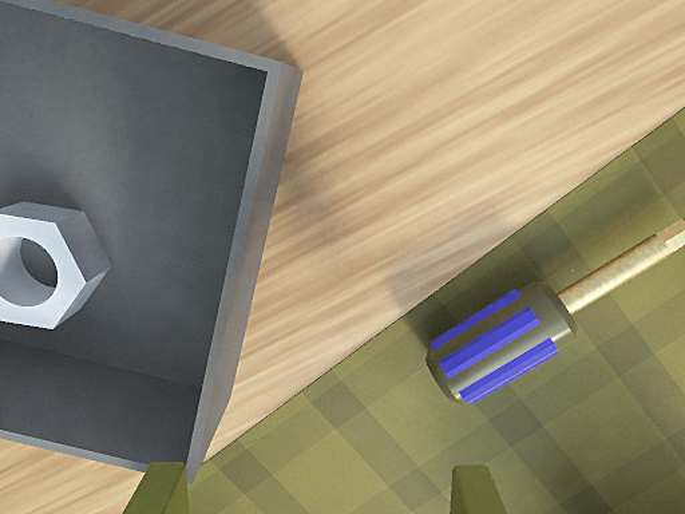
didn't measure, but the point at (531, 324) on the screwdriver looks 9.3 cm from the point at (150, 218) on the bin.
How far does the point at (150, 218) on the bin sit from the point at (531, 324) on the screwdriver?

about 14 cm

